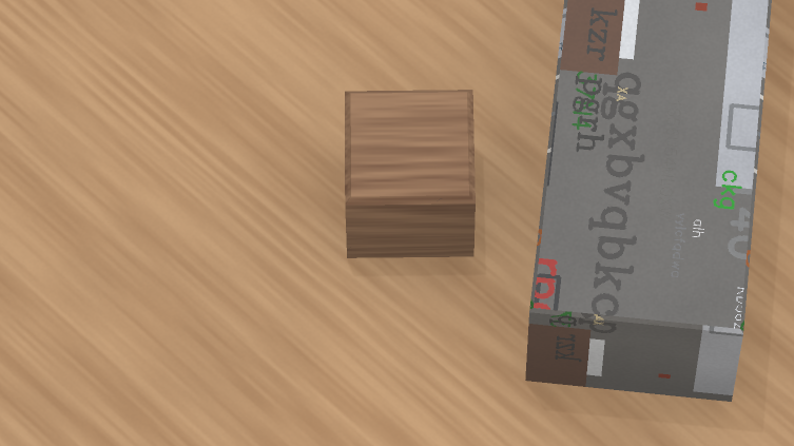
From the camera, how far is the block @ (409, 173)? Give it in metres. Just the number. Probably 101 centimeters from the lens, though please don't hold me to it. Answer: 0.879
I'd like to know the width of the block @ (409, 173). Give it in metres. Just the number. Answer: 0.029
